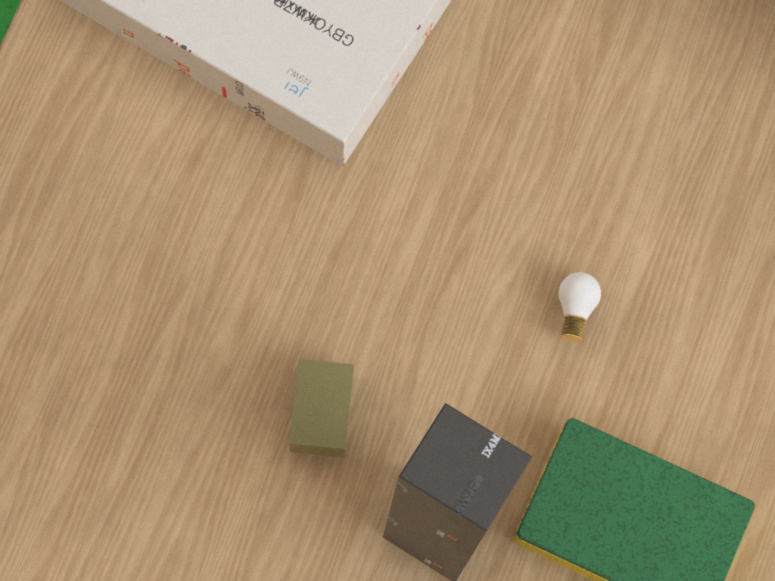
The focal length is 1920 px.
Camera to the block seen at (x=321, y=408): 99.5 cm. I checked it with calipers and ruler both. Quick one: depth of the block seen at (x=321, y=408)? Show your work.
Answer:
Depth ≈ 99.5 cm (given)
So the depth is 99.5 cm.
